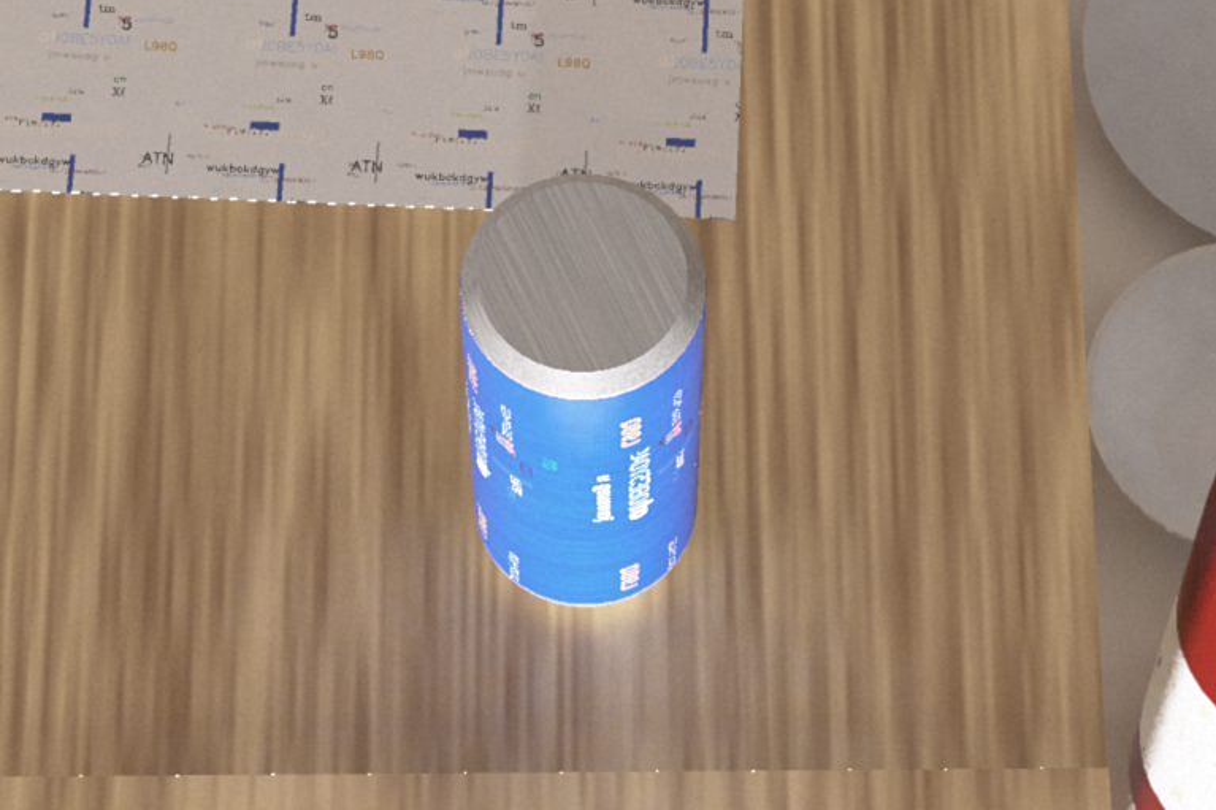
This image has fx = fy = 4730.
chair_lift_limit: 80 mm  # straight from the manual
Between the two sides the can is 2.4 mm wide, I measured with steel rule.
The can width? Roughly 52 mm. The 2.4 mm figure must have the wrong number or unit.
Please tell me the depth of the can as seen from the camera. 1005 mm
